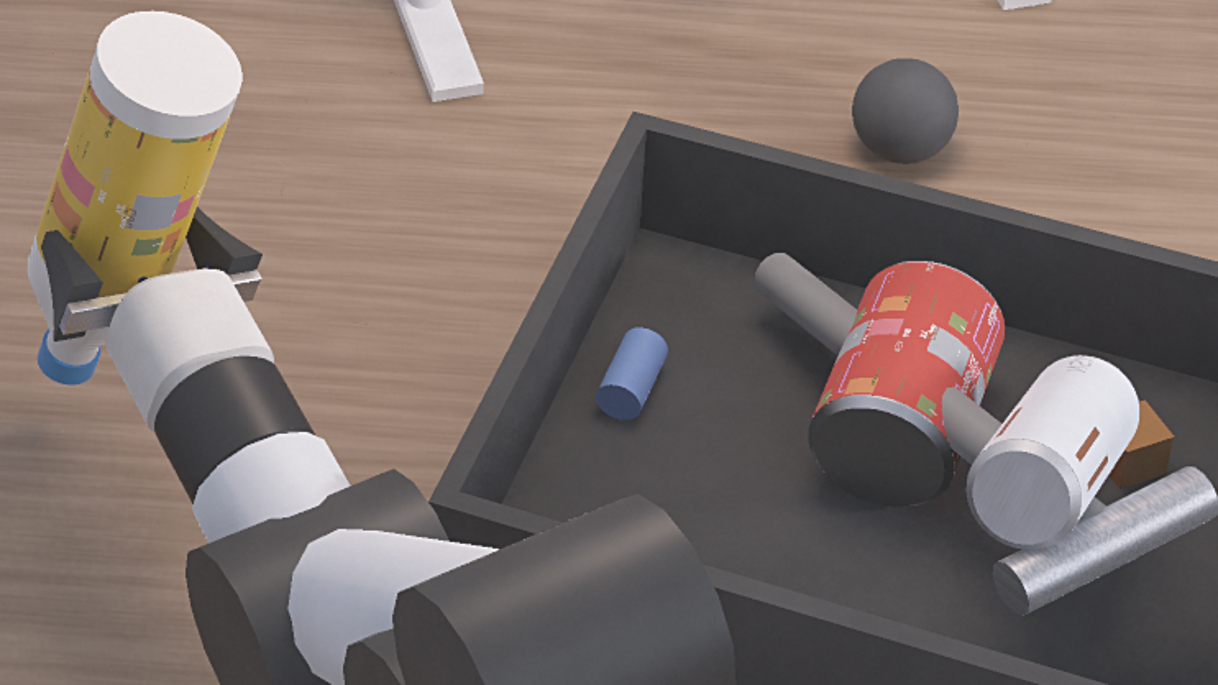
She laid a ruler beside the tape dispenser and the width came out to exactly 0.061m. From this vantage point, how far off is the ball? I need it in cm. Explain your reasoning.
Physical span ≈ 5.6 cm
Endpoints: (868, 73), (941, 147)
Span in the image = √((941 - 868)² + (147 - 73)²) = 104 px
Focal length ≈ 3290 px
Distance = focal length × physical span / span in the image = 3290 × 5.6 / 104 = 177.2 cm
